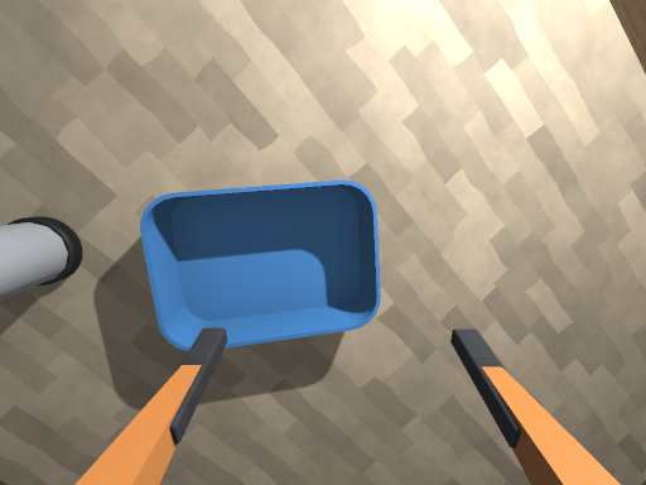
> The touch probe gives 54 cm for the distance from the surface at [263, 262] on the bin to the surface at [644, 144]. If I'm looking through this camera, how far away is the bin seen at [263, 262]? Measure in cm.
34.6 cm
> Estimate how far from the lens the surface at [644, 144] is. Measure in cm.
39.3 cm
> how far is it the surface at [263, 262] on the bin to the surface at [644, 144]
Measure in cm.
54 cm
